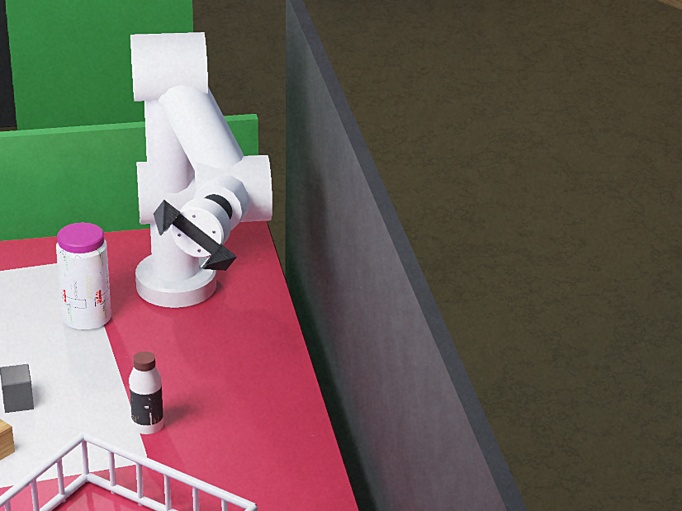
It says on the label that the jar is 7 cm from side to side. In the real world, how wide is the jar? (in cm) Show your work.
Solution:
Actual size ~ 7.0 cm (from the question)
There's nothing to calculate: the width is 7.0 cm.
